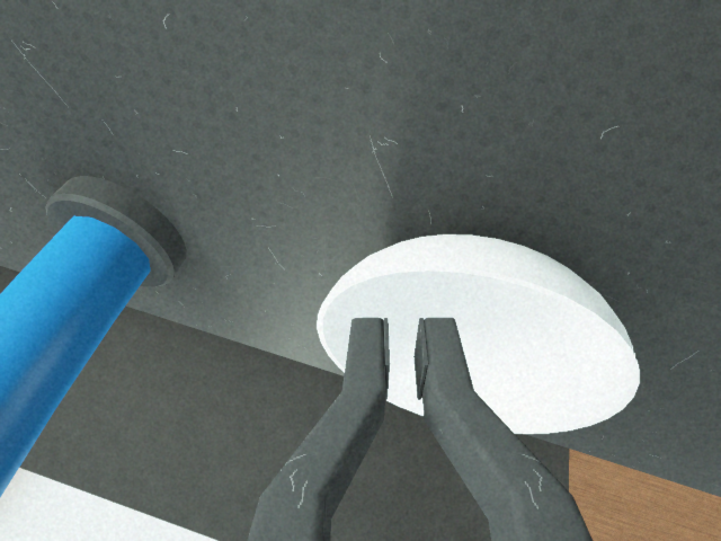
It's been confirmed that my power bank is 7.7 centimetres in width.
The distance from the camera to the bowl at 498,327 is 27.3 centimetres.
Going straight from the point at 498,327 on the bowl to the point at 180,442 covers 57.9 centimetres.
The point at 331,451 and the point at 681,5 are 15.8 centimetres apart.
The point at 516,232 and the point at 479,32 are 9.6 centimetres apart.
